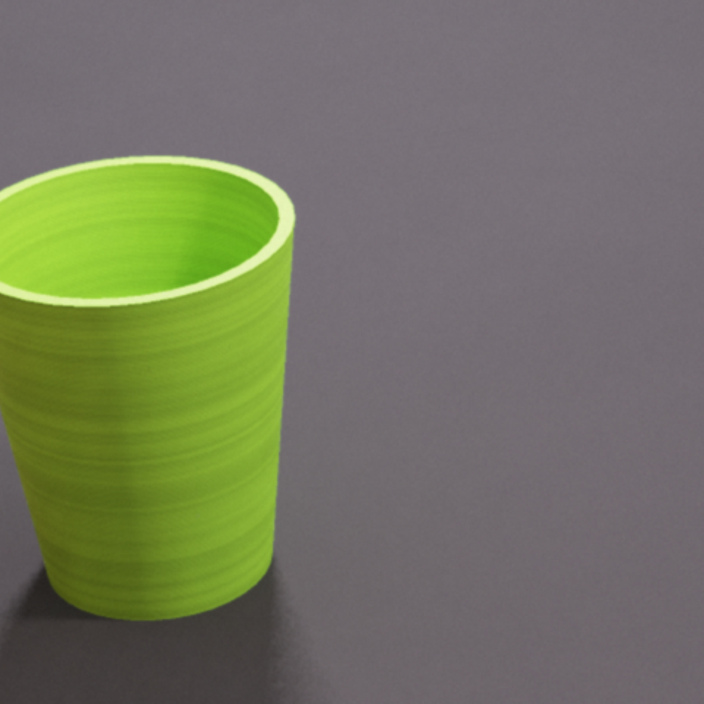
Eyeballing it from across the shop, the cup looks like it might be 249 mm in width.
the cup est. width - 61 mm
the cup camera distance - 637 mm
